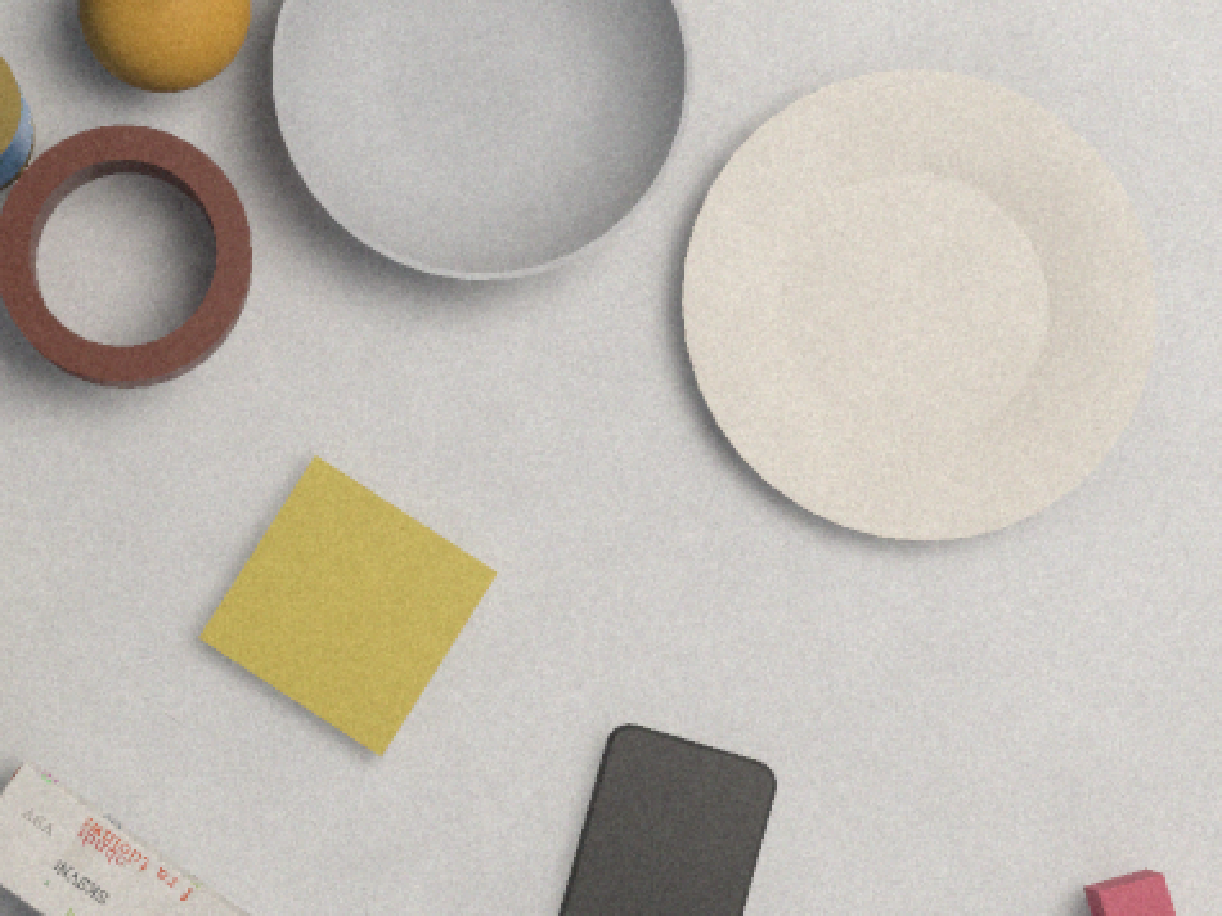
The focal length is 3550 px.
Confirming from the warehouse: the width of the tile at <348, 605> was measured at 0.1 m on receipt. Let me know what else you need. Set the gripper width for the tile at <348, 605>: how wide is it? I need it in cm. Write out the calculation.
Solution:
Actual size = 10.0 cm (your figure)
No estimate is needed, so the answer is 10.0 cm.
